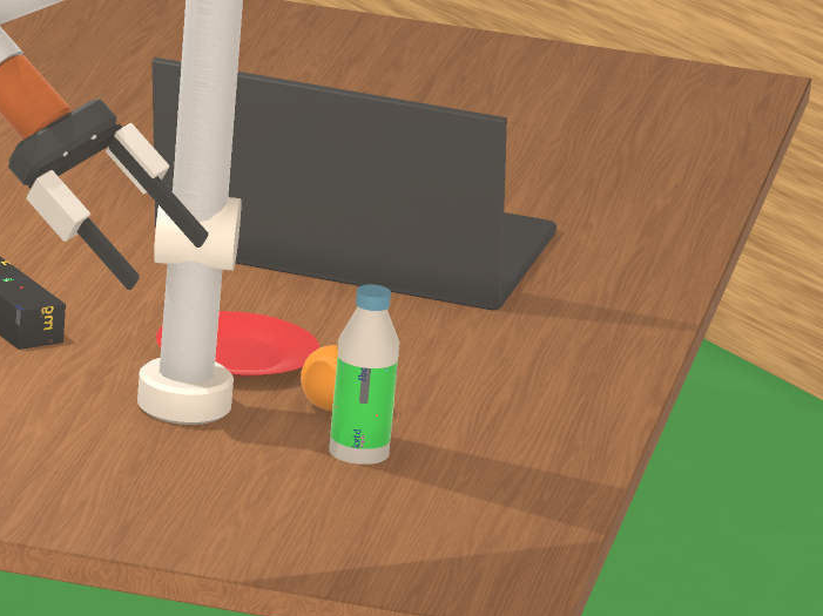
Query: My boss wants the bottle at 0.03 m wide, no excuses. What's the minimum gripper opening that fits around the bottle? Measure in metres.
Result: 0.05 m.
